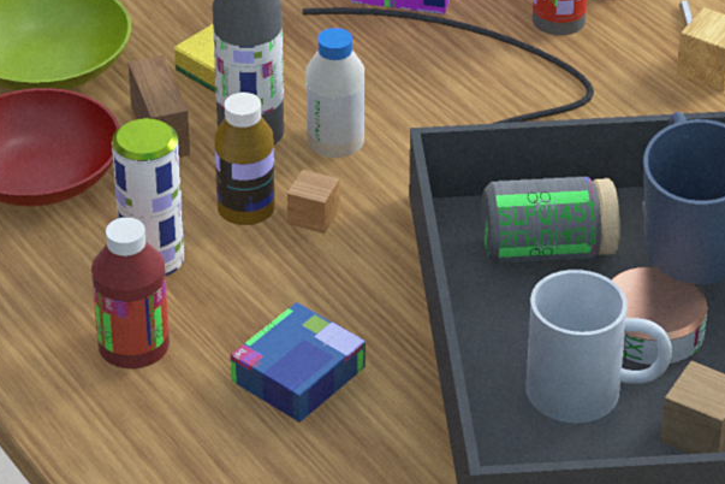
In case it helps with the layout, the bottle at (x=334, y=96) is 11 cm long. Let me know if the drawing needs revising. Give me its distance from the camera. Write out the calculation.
True span ≈ 11.0 cm (as stated)
Edge pixels: (335, 28), (335, 157)
Span in the image = 157 − 28 = 129 px
Focal length ≈ 2360 px
Distance from the camera = focal length × true span / span in the image = 2360 × 11.0 / 129 = 201.2 cm
